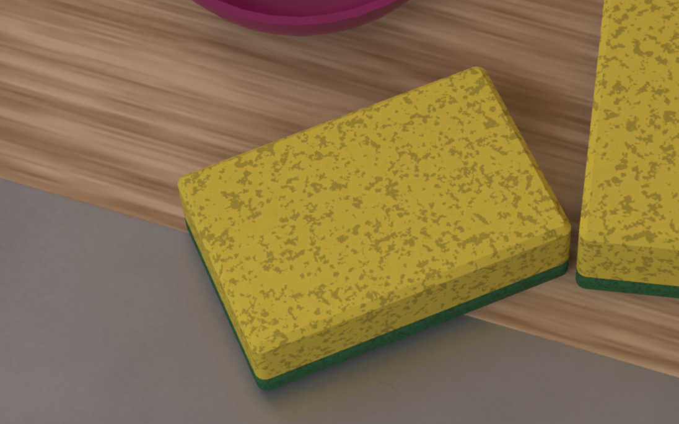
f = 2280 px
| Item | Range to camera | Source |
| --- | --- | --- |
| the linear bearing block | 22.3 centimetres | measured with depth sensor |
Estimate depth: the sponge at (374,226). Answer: 63.6 centimetres
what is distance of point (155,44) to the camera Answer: 70.4 centimetres
